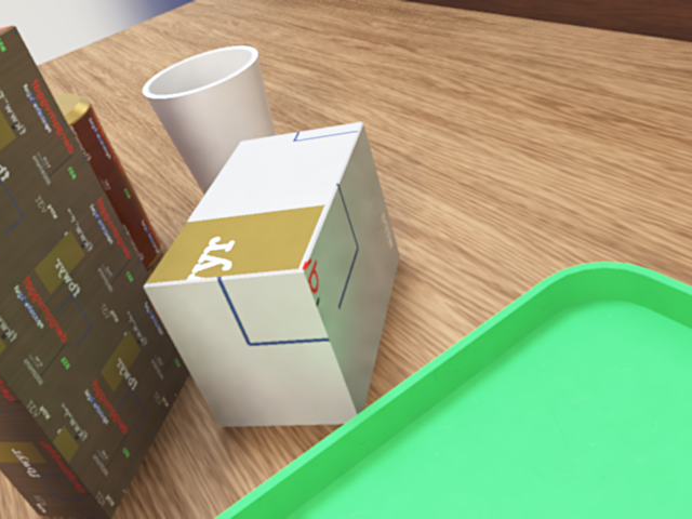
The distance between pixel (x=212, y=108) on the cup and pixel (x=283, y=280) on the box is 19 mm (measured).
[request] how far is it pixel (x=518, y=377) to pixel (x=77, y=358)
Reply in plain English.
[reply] That's roughly 17.8 cm.
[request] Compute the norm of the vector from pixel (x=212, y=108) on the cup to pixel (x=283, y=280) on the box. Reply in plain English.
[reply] Roughly 18.6 cm. The 19 mm figure must have the wrong number or unit.
